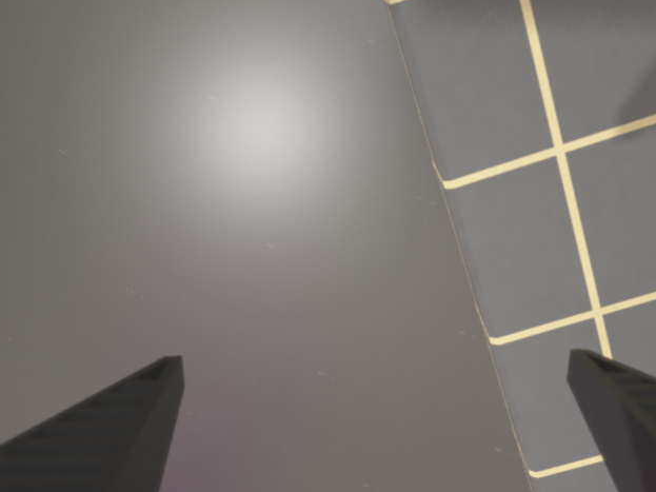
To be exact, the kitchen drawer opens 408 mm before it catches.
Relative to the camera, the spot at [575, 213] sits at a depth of 204 mm.
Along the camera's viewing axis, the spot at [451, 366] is 1224 mm out.
